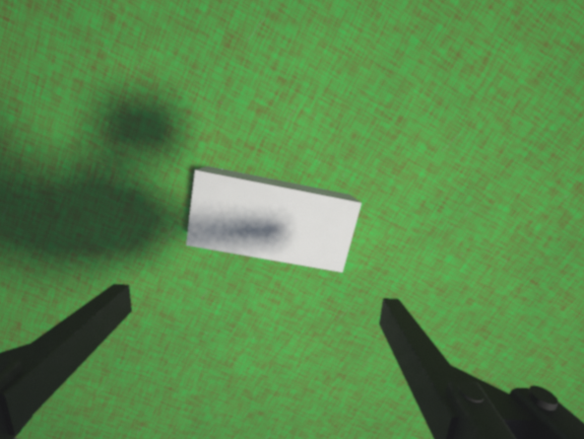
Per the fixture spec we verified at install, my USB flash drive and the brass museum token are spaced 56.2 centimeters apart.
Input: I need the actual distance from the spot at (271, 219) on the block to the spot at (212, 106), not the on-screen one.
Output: 9.6 centimeters
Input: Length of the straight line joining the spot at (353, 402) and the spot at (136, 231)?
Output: 26.8 centimeters
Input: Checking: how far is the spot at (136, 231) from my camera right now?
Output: 23.1 centimeters
